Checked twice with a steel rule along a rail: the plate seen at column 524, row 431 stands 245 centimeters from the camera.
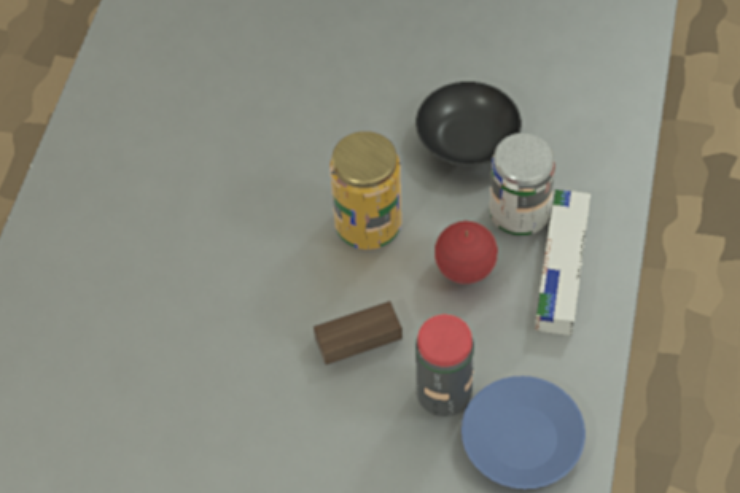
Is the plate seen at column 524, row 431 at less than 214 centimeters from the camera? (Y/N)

N

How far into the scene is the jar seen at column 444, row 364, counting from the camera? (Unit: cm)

233

